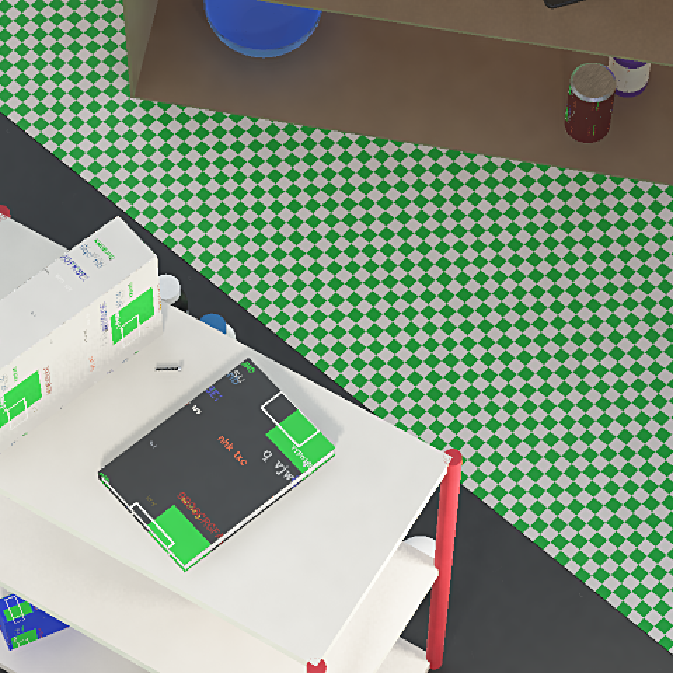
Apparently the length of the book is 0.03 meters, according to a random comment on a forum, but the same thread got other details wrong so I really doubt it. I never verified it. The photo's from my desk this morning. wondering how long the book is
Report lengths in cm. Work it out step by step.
Distance from the camera ≈ 308.0 cm
Opposite edges: (140, 522), (292, 404)
Apparent span = √((292 − 140)² + (522 − 404)²) = 192 px
Focal length ≈ 3390 px
True span = distance from the camera × apparent span ÷ focal length = 308.0 × 192 ÷ 3390 = 17.4 cm
